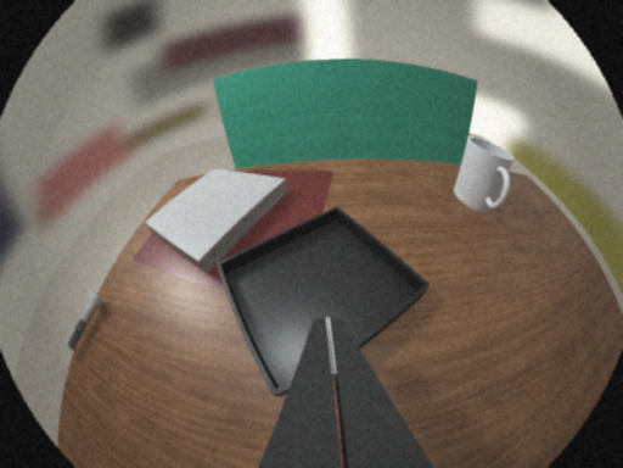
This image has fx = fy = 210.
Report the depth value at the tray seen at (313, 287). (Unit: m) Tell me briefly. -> Roughly 0.19 meters.
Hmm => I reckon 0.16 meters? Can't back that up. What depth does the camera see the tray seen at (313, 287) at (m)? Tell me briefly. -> 0.19 meters.
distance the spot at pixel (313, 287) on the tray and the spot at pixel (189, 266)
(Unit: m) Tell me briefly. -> Roughly 0.157 meters.
